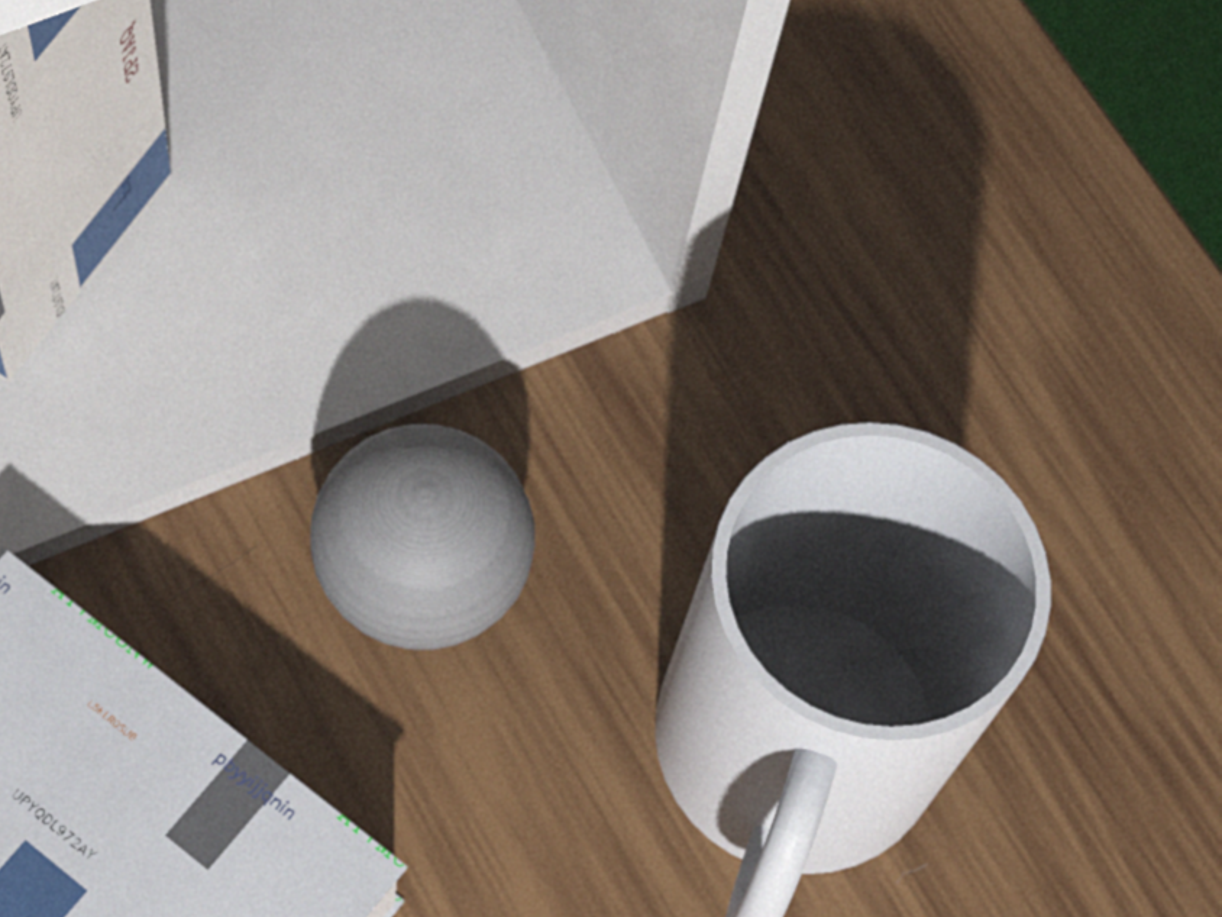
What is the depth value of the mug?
69.7 centimeters.
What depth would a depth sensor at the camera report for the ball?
65.1 centimeters.
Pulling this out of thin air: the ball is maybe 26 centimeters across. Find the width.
5.5 centimeters.
